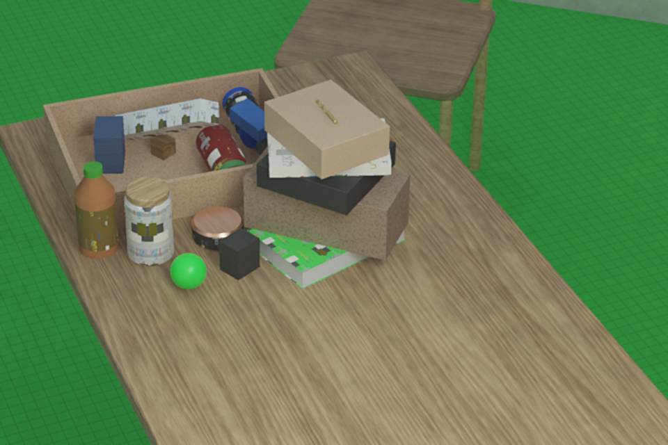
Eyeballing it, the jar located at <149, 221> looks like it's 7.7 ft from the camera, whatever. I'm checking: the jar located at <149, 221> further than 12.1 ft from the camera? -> no
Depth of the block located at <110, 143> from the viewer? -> Maybe 10.4 ft.
